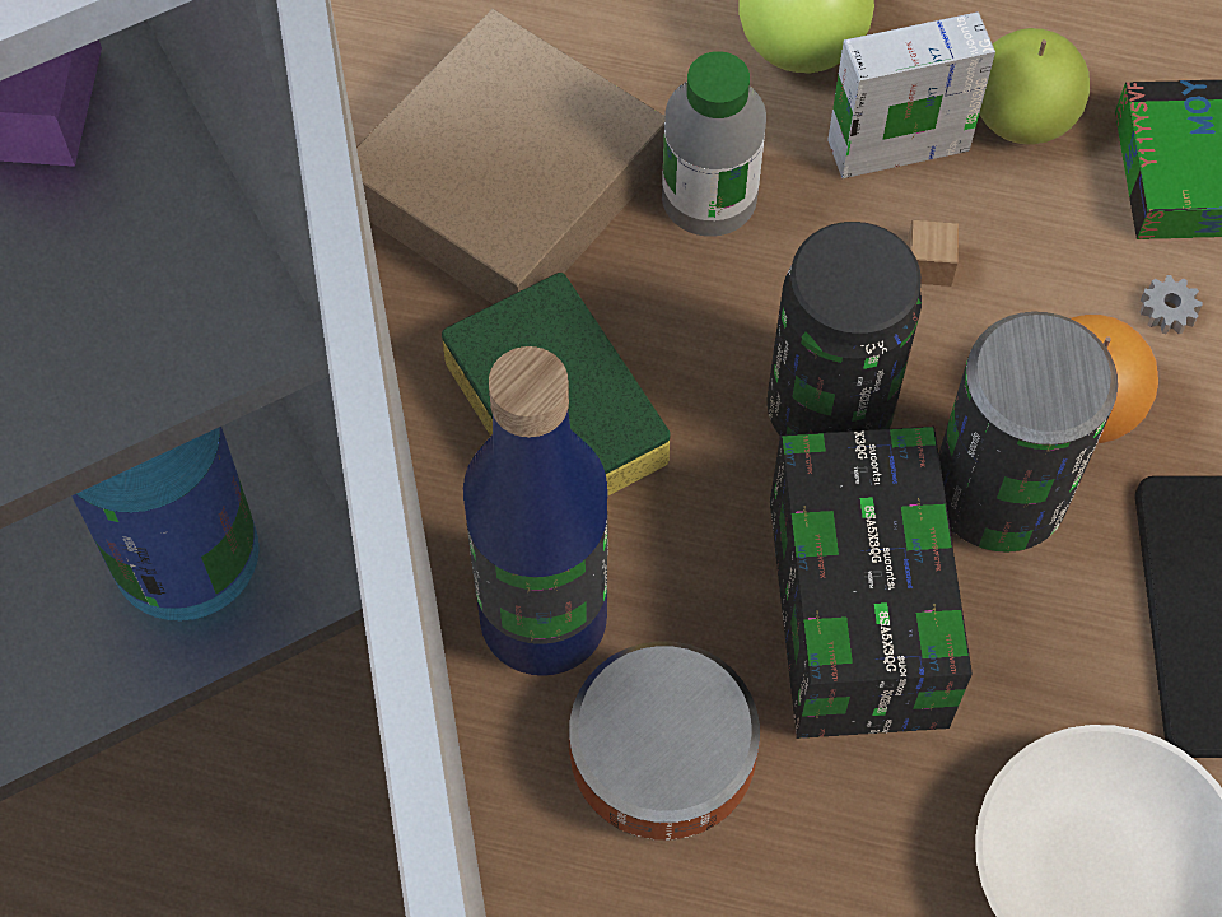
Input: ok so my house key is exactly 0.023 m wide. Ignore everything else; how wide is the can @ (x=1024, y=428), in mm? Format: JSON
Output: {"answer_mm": 64}
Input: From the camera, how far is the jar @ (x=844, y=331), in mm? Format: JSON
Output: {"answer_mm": 952}
